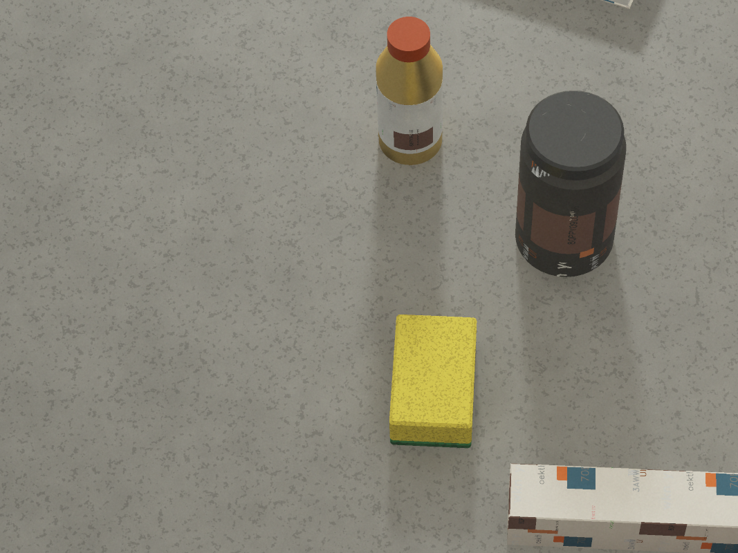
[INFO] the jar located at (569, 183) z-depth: 1.4 metres.
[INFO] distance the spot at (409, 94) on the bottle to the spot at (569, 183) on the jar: 0.15 metres.
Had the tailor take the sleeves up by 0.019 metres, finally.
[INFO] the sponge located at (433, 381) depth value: 1.42 metres.
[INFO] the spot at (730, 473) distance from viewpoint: 1.37 metres.
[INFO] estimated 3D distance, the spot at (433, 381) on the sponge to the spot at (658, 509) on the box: 0.18 metres.
